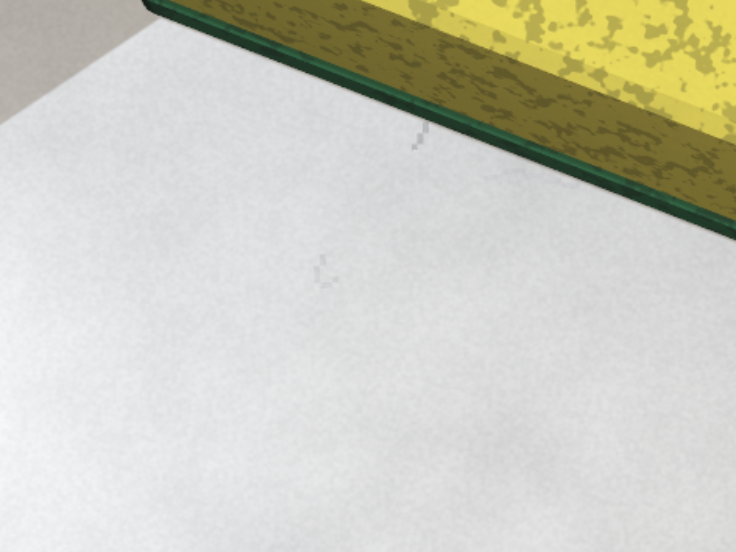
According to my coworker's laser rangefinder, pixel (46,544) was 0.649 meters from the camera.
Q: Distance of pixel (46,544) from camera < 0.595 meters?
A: No
